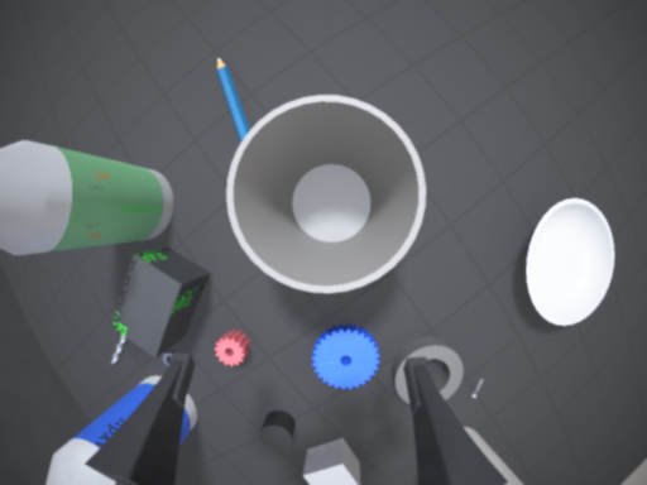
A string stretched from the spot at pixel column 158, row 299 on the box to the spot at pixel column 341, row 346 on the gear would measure 131 millimeters.
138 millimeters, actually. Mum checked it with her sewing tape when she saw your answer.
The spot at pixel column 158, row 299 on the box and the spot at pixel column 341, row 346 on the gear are 138 millimeters apart.
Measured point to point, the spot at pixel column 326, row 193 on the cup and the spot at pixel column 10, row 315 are 652 millimeters apart.
